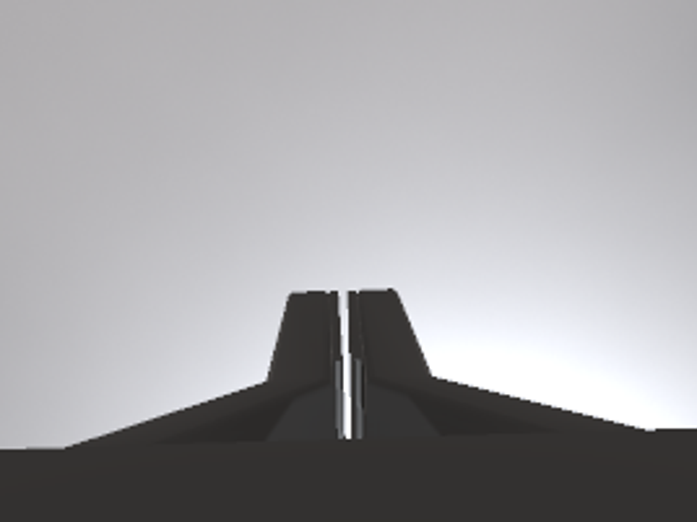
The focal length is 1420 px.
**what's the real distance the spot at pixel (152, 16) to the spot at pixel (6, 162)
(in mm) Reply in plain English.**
Straight-line distance, the spot at pixel (152, 16) to the spot at pixel (6, 162): 37 mm.

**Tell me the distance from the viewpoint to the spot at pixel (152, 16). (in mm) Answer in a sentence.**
The depth of the spot at pixel (152, 16) is 239 mm.

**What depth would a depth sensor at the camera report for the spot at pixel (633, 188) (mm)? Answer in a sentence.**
The spot at pixel (633, 188) is at a depth of 248 mm.

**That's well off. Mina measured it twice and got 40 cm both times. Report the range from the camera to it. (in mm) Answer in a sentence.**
Relative to the camera, the spot at pixel (633, 188) sits at a depth of 400 mm.

